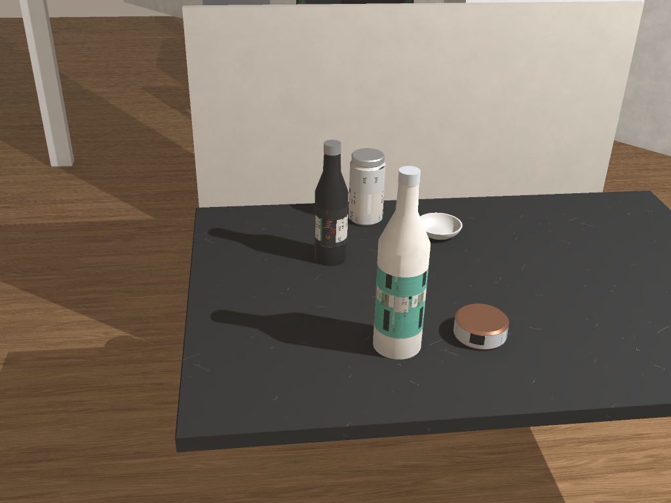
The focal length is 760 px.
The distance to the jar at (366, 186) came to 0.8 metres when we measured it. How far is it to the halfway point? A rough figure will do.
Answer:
0.4 metres.
